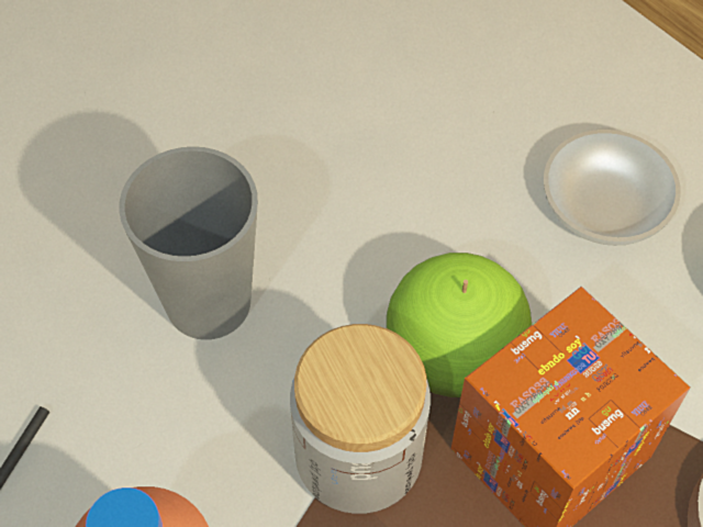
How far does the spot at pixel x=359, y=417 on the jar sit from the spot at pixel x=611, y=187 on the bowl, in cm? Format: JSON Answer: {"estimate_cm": 27.6}
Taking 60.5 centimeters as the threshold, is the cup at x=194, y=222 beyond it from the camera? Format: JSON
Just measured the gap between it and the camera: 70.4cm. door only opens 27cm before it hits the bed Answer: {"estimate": true}
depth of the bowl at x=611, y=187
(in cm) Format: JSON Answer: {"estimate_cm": 77.1}
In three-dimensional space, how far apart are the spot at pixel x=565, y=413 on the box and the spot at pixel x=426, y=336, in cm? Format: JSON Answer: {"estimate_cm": 9.1}
